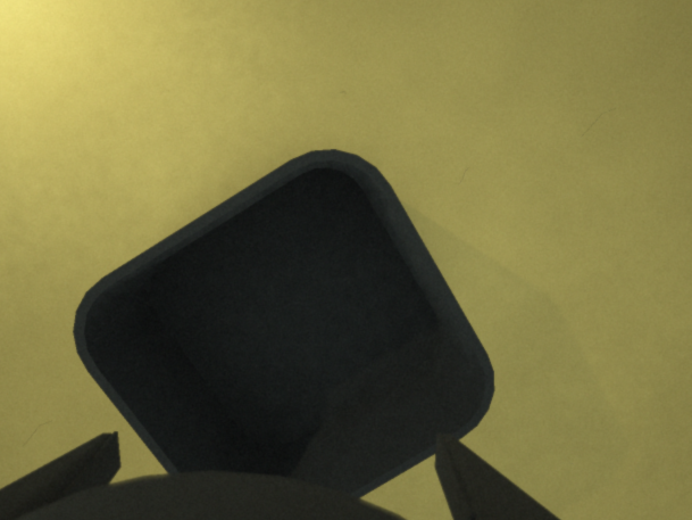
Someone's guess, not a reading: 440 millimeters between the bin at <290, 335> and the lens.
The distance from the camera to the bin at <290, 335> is 227 millimeters.
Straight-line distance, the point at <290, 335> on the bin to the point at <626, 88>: 210 millimeters.
